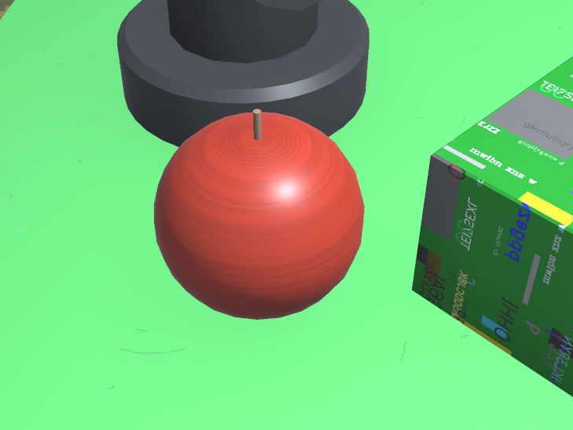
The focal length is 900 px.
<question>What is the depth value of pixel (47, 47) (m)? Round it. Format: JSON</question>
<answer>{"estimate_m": 0.45}</answer>
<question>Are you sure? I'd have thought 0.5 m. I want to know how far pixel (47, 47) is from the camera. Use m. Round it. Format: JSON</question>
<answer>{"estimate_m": 0.45}</answer>
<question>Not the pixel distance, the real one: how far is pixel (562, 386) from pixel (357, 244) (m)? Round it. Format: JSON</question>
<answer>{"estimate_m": 0.08}</answer>
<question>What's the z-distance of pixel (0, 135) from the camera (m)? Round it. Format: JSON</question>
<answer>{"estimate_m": 0.39}</answer>
